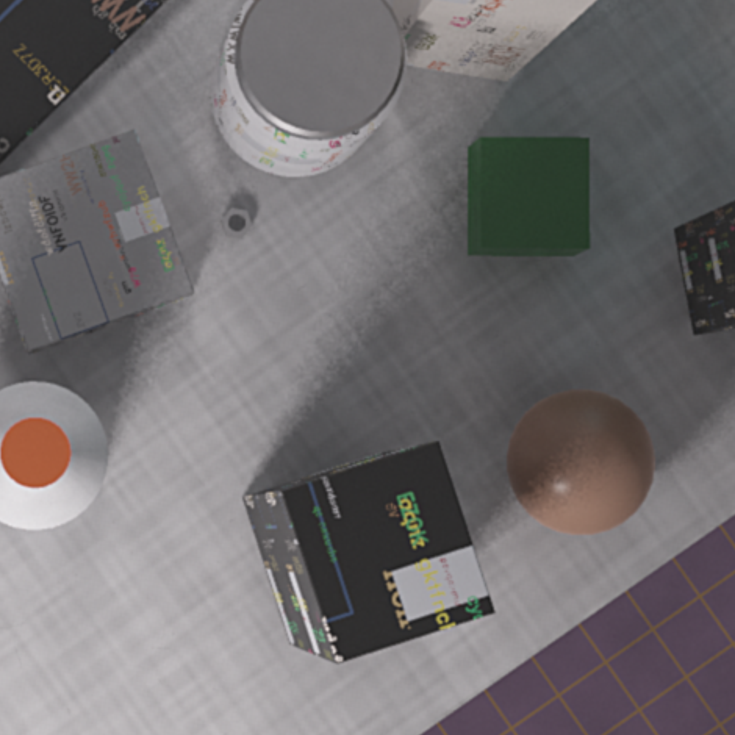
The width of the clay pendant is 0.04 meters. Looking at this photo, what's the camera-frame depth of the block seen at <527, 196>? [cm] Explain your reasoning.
Actual size ≈ 5.5 cm
Edges: (468, 196), (588, 196)
Apparent size = 588 - 468 = 120 px
Focal length ≈ 3100 px
Depth = focal length × actual size / apparent size = 3100 × 5.5 / 120 = 142.1 cm
